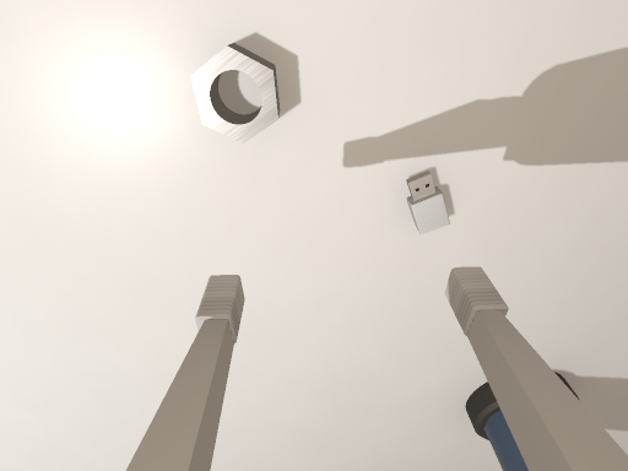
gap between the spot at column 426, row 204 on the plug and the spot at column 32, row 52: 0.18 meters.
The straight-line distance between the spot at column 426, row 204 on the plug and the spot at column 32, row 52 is 0.18 meters.
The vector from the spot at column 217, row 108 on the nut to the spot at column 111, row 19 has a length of 0.05 meters.
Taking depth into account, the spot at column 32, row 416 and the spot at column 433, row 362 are 0.33 meters apart.
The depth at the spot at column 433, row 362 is 0.26 meters.
